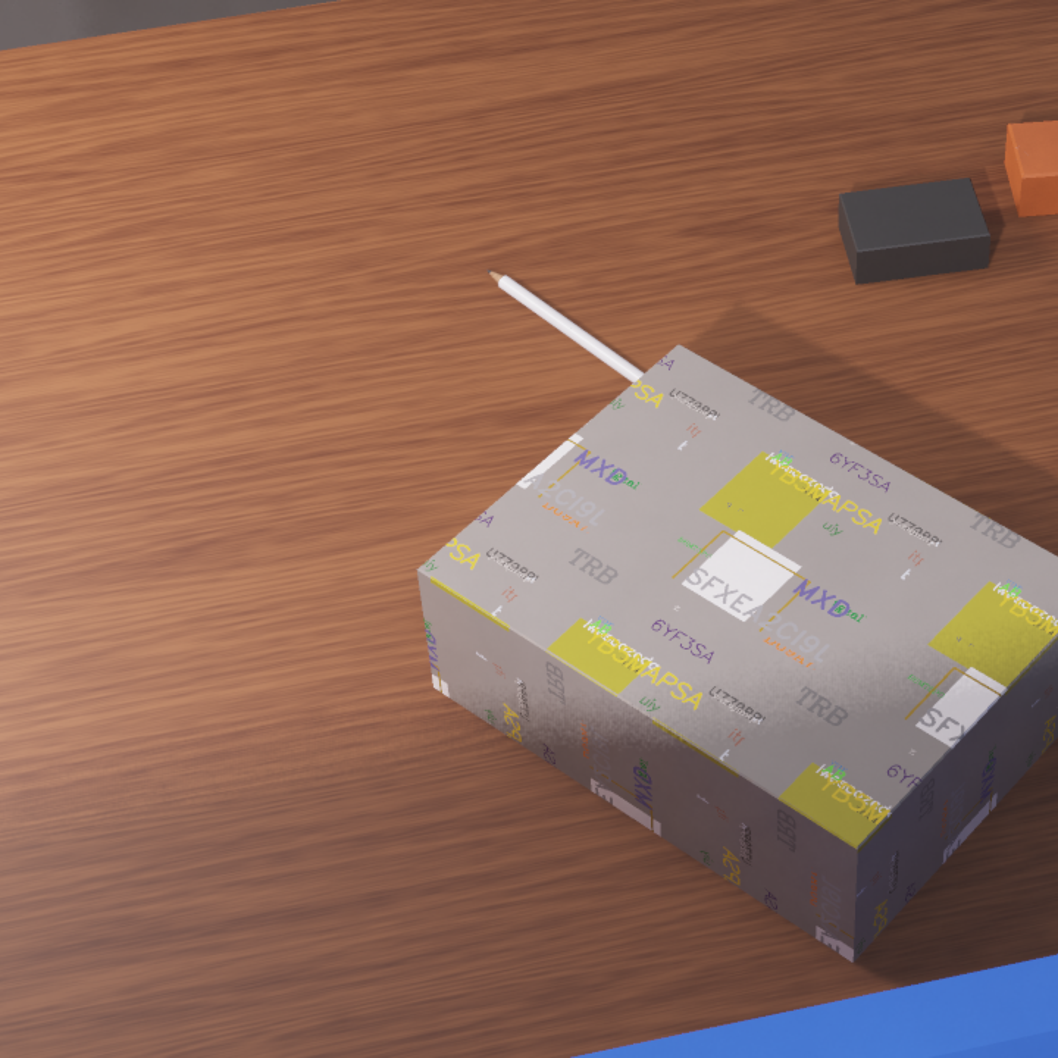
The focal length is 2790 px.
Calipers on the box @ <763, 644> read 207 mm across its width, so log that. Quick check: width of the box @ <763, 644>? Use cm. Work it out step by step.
Real span = 20.7 cm (as stated)
No estimate is needed, so the answer is 20.7 cm.
